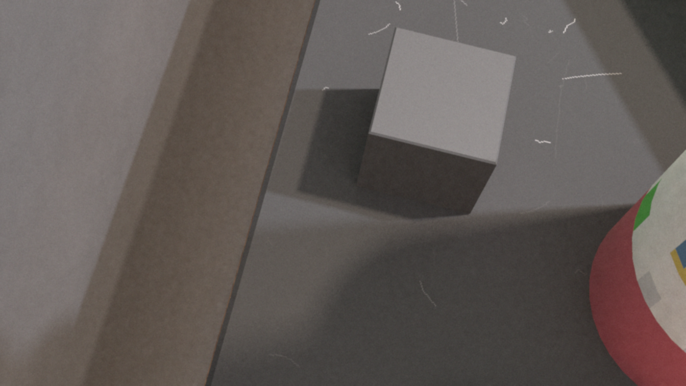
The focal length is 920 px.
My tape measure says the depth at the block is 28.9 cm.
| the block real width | 4.1 cm |
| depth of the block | 28.9 cm |
